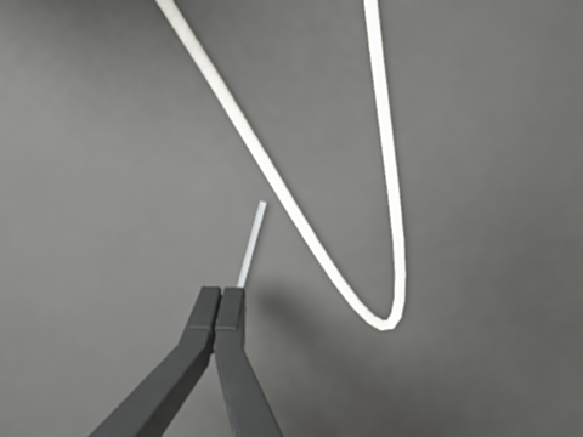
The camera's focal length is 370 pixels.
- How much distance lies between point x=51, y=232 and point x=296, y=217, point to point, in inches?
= 3.8
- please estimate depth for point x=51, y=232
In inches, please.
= 5.6
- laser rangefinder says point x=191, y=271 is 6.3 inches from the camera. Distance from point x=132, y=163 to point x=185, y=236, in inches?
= 1.4
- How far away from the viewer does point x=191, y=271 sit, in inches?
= 6.3
